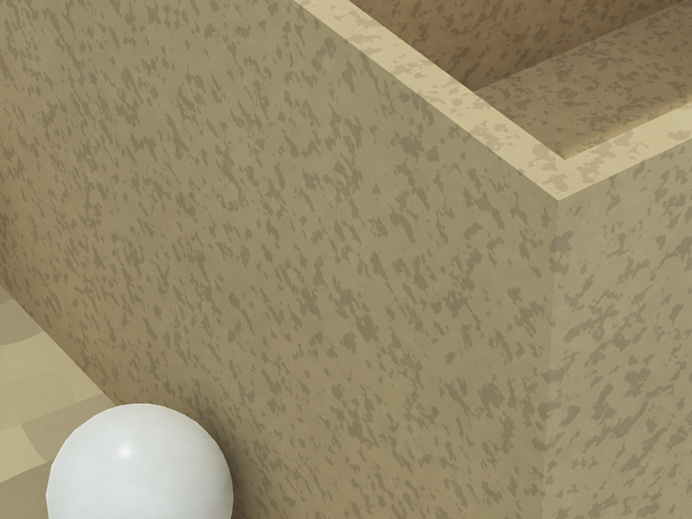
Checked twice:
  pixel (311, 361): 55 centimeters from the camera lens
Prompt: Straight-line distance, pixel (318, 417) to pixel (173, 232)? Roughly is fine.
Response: About 6 centimeters

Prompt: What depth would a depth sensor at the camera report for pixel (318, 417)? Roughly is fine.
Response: About 56 centimeters

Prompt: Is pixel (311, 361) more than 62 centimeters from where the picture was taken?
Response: No

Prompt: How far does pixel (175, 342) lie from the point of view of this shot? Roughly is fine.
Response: About 62 centimeters

